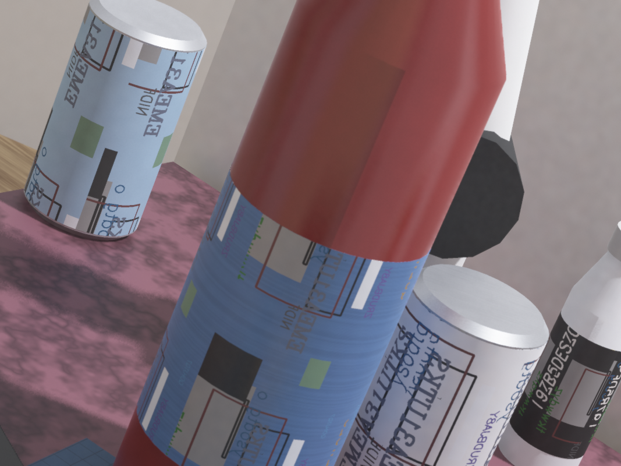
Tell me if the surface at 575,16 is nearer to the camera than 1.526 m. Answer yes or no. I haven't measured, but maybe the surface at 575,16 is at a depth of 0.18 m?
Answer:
yes
